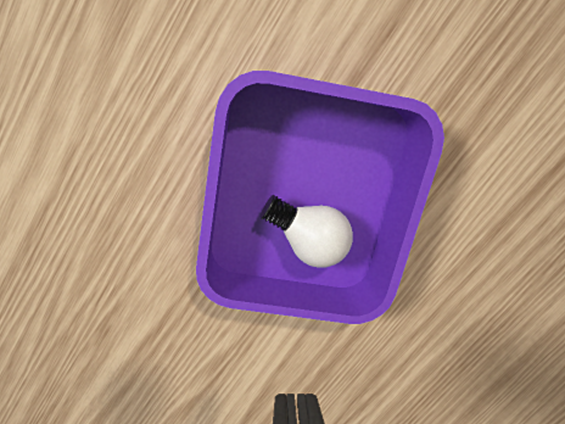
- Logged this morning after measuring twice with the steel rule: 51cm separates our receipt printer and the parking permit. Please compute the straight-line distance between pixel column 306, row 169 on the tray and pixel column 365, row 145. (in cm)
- 4 centimeters
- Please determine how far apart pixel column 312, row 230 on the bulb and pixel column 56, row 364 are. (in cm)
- 22 centimeters
